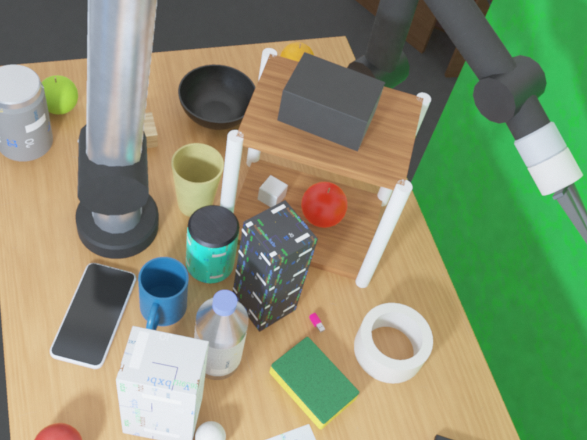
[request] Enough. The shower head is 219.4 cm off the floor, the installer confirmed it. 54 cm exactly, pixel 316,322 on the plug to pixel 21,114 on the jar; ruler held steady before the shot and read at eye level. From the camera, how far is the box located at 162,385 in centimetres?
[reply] 86.1 cm
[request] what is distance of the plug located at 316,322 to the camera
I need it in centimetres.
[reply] 112.7 cm
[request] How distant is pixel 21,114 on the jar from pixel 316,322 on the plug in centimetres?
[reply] 54 cm
